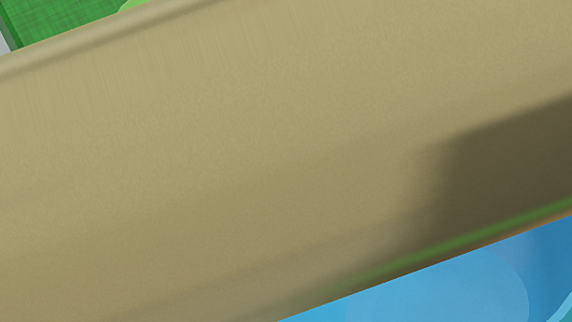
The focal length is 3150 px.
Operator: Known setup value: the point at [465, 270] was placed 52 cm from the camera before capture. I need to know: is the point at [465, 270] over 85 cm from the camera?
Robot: no
